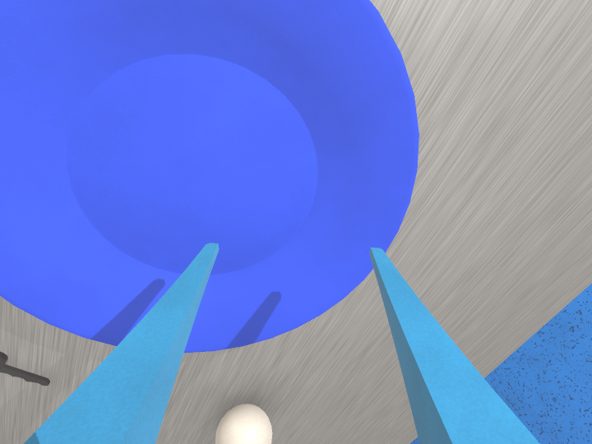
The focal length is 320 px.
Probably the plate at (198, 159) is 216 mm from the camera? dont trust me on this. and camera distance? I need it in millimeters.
151
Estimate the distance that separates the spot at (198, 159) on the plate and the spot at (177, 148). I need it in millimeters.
11
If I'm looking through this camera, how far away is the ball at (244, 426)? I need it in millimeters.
251
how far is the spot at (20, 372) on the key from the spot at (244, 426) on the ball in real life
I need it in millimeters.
160
